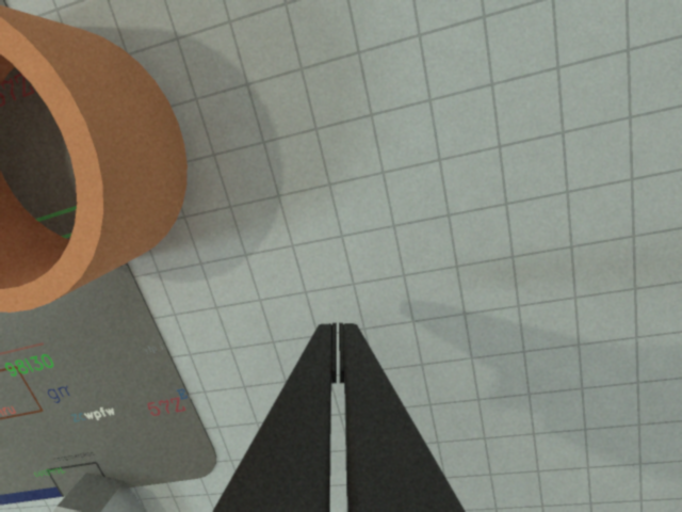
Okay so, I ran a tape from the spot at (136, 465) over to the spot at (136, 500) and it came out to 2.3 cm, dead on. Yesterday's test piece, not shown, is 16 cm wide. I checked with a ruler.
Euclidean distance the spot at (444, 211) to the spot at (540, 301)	4.9 cm
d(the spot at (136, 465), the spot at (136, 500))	2.3 cm
